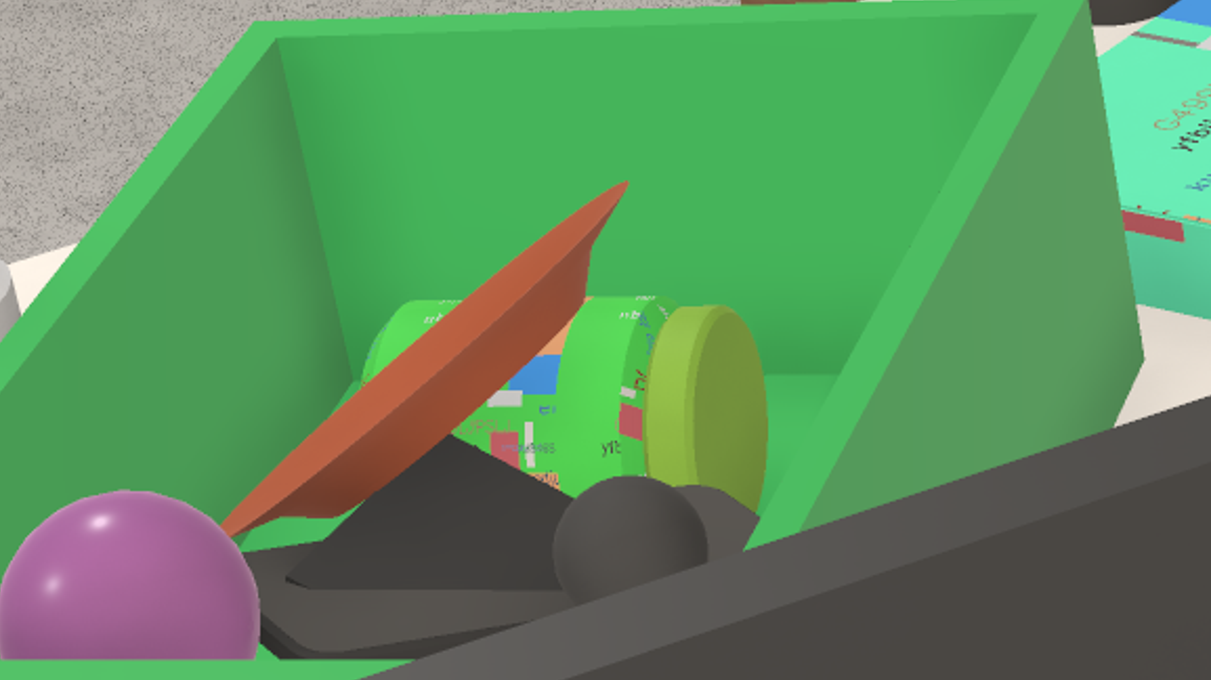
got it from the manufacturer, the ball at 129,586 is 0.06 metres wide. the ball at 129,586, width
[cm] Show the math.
Actual span = 6.0 cm (from the question)
There's nothing to calculate: the width is 6.0 cm.
